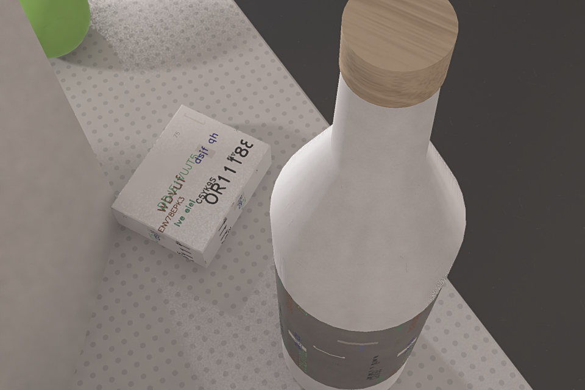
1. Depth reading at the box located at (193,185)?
49 centimetres
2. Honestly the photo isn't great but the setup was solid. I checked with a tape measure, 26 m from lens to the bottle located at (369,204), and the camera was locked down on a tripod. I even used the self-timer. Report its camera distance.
26 m can't be right. It looks like about 26 centimetres.
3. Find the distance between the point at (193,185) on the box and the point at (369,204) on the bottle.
25 centimetres
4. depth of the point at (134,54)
57 centimetres
